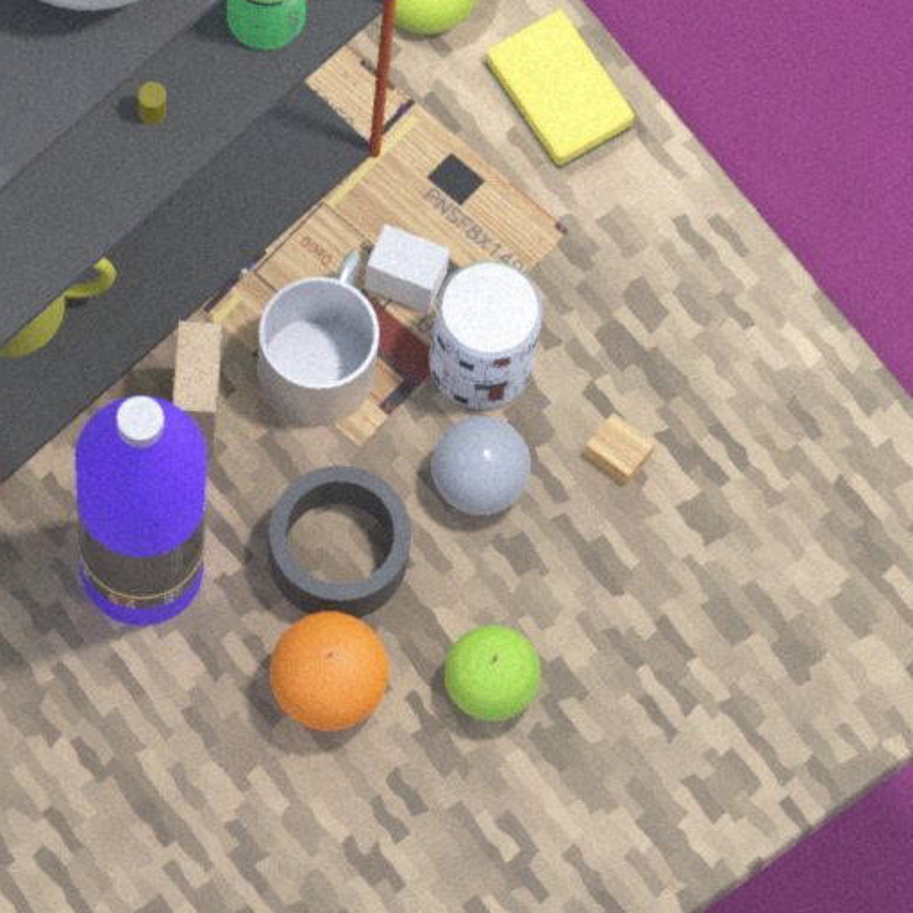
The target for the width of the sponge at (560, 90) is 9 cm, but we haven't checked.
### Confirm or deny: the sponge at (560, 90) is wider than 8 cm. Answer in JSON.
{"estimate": false}

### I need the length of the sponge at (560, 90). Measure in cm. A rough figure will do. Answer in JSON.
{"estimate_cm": 10}

